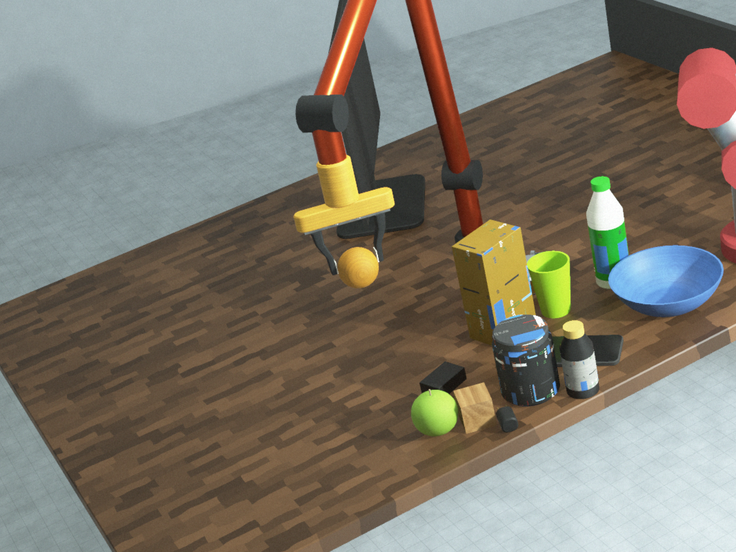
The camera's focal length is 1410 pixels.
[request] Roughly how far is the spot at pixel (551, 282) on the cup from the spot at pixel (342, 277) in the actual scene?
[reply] 0.38 m
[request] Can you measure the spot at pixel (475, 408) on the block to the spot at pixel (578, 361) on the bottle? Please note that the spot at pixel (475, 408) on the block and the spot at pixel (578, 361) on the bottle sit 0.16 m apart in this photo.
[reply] 0.16 m
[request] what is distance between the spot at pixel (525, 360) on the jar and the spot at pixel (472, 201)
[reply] 0.48 m
